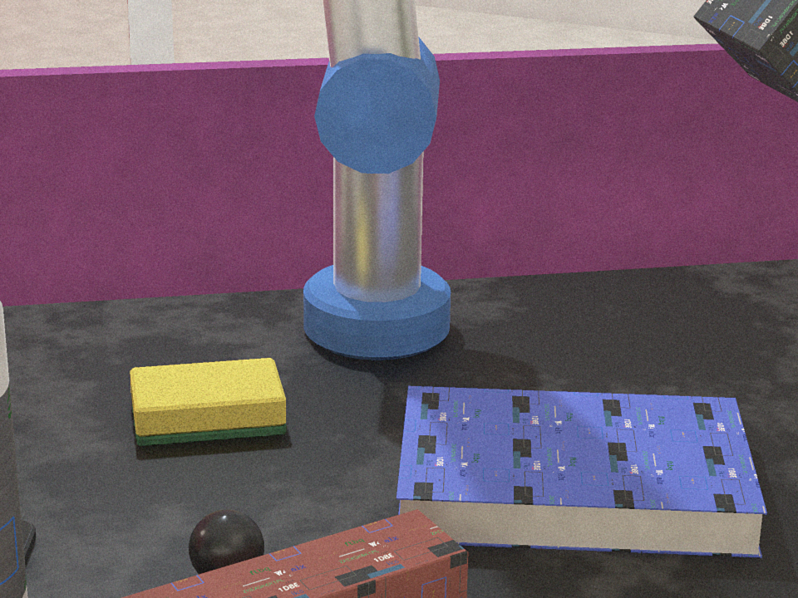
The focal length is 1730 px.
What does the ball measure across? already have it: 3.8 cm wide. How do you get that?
Physical size = 3.8 cm (from the question)
So the width is 3.8 cm.
